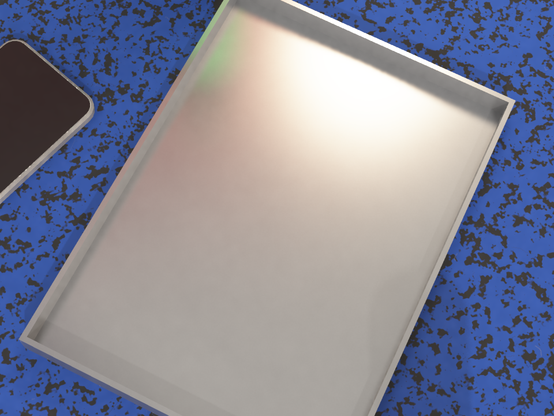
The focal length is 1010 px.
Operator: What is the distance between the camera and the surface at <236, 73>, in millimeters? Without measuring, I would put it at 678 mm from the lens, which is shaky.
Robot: 623
